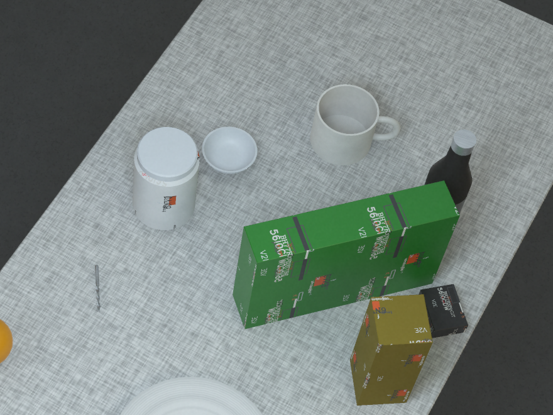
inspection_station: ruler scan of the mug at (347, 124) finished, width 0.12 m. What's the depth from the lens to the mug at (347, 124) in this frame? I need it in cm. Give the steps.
Physical size ≈ 12.0 cm, as given
Edges: (318, 155), (374, 99)
Size in the image = √((374 - 318)² + (155 - 99)²) = 79 px
Focal length ≈ 1470 px
Distance = focal length × physical size / size in the image = 1470 × 12.0 / 79 = 223.3 cm
